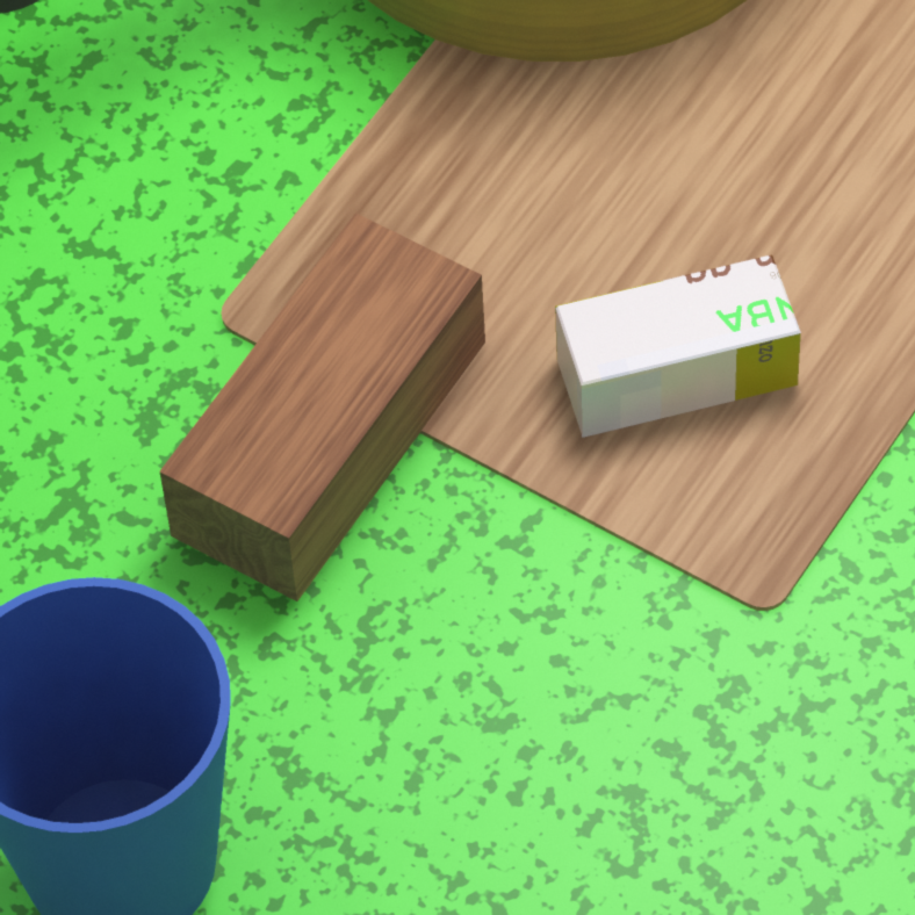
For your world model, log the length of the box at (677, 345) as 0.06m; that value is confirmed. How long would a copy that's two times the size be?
0.12m
